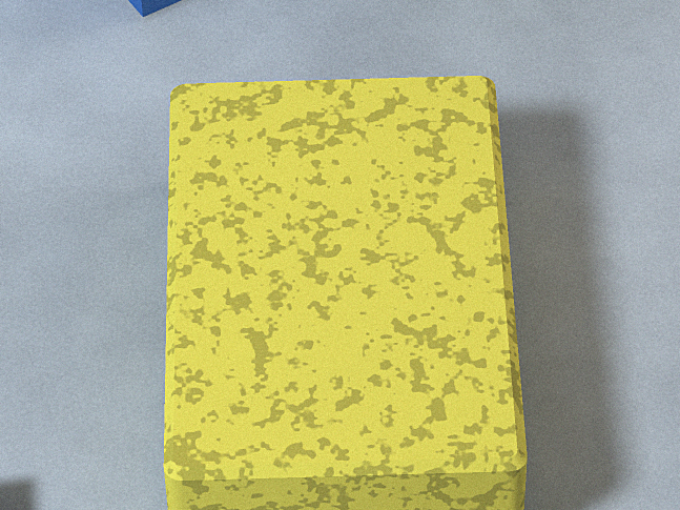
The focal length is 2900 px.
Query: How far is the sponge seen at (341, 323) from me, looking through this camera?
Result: 596mm
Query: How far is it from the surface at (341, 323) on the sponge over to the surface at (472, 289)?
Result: 29mm
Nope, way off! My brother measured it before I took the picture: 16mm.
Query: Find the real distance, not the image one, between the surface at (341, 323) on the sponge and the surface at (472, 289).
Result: 16mm
